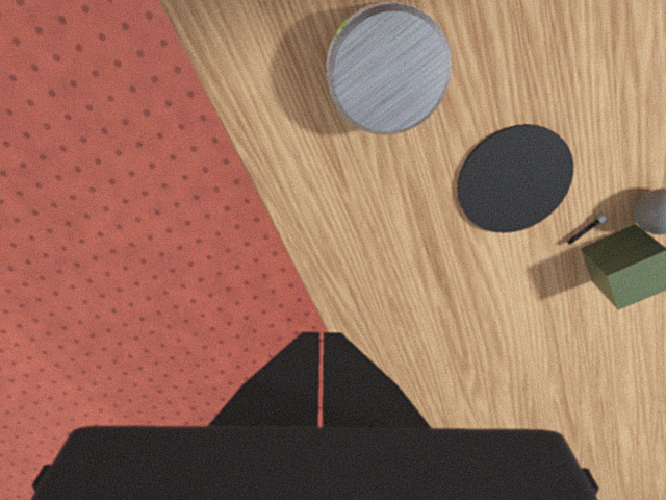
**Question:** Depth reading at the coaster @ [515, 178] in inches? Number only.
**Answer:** 15.3

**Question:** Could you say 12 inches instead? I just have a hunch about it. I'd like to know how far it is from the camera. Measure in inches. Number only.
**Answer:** 15.3

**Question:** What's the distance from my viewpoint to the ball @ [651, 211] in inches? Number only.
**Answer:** 15

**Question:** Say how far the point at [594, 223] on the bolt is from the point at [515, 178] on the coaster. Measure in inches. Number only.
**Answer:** 3.6

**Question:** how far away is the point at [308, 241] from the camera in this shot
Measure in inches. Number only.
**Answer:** 16.4

